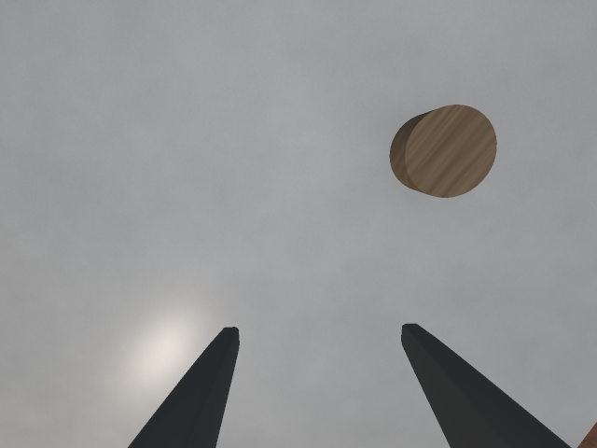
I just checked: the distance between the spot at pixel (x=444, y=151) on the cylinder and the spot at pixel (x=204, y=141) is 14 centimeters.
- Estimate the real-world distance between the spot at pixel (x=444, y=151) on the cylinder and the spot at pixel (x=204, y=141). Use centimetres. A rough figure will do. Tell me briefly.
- I'll go with the given 14 centimeters.
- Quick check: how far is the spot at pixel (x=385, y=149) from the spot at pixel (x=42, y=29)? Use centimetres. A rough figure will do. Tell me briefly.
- Straight line: 21 centimeters.
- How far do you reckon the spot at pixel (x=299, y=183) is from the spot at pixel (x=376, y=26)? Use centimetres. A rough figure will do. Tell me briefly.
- Straight line: 10 centimeters.
